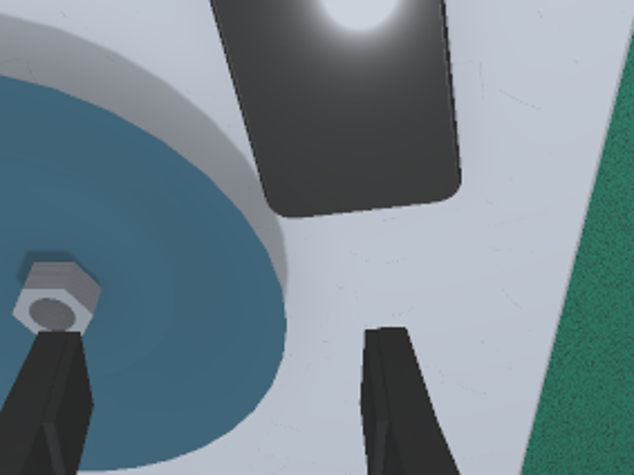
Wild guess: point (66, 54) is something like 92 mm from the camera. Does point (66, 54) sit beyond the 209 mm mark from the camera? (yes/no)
Yes.
